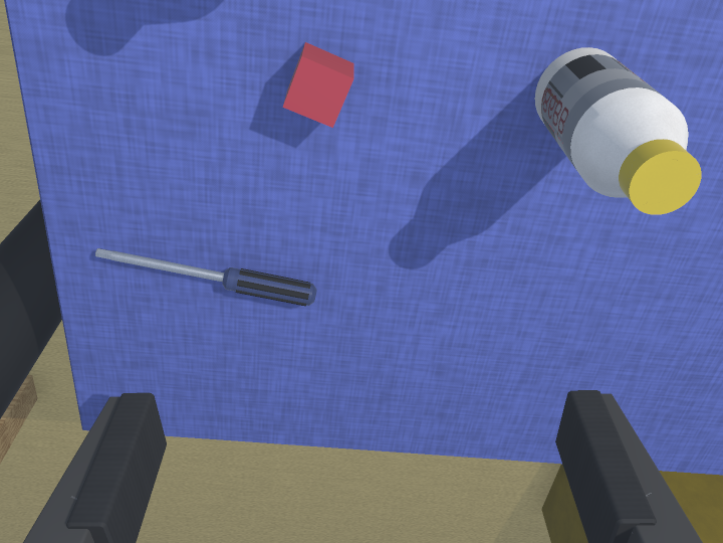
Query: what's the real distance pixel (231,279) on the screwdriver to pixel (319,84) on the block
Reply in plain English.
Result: Pixel (231,279) on the screwdriver and pixel (319,84) on the block are 5.9 inches apart.
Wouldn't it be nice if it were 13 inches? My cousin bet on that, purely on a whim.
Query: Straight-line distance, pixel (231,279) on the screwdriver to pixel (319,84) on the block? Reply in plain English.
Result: The vector from pixel (231,279) on the screwdriver to pixel (319,84) on the block has a length of 5.9 inches.
